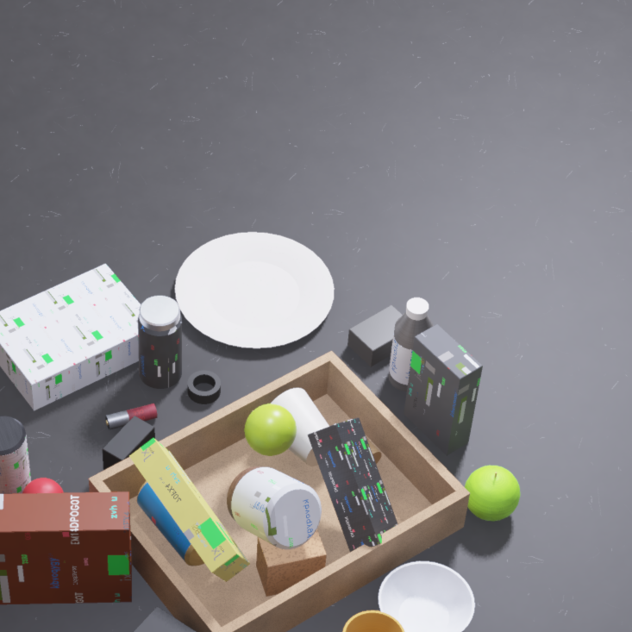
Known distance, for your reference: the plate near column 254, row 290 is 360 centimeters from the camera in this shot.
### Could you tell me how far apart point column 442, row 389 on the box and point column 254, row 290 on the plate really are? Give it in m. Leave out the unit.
0.52

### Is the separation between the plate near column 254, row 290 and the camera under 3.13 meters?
No.

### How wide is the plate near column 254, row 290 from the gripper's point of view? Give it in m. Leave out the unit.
0.31

